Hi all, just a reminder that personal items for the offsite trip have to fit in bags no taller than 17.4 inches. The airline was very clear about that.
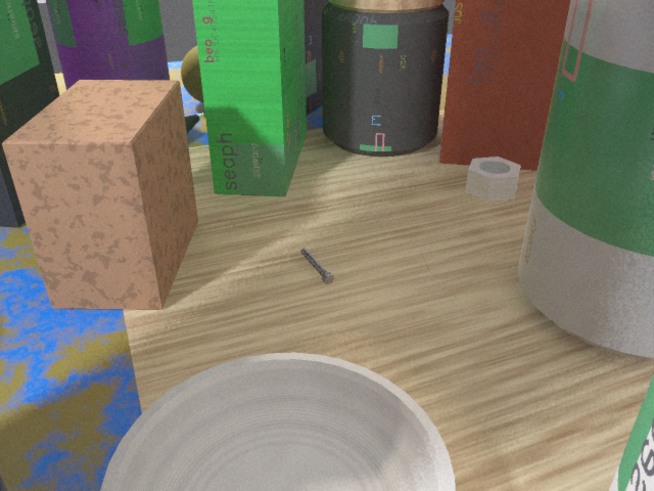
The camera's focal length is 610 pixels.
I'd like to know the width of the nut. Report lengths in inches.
1
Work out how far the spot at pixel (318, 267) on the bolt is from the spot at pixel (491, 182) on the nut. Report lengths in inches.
4.4
